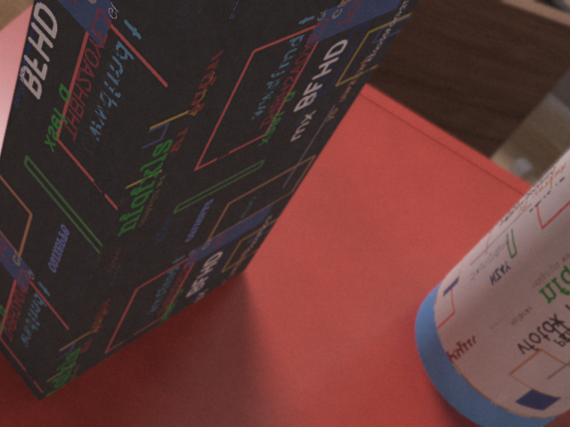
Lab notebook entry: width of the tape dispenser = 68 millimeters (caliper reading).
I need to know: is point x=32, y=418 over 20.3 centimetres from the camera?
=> yes
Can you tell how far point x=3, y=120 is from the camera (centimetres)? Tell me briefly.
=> Close to 32.2 centimetres.
